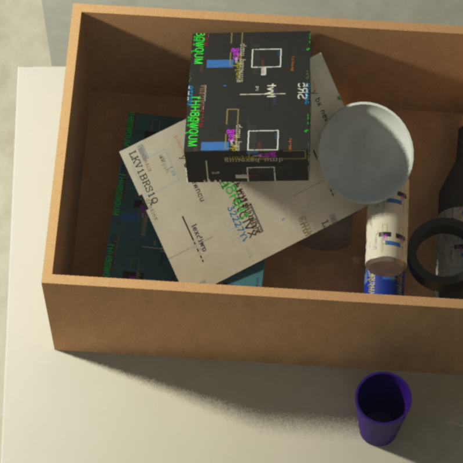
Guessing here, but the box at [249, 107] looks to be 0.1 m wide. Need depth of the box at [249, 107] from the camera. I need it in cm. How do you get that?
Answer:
True size ≈ 15.7 cm
Endpoints: (187, 106), (311, 106)
Size in the image = 311 − 187 = 124 px
Focal length ≈ 2240 px
Depth = focal length × true size ÷ size in the image = 2240 × 15.7 ÷ 124 = 283.6 cm
